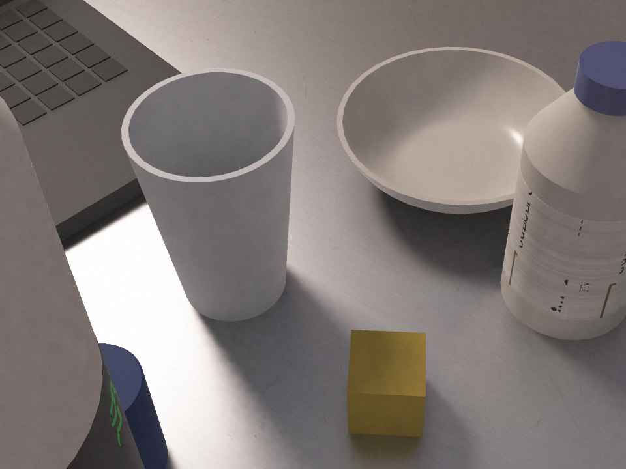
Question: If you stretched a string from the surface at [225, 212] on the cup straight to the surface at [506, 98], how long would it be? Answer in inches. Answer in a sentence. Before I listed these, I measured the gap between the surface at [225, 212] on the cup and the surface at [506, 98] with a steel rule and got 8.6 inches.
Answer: I get 8.6 inches.

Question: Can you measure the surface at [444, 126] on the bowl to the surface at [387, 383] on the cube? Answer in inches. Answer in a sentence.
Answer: It comes to 7.8 inches.

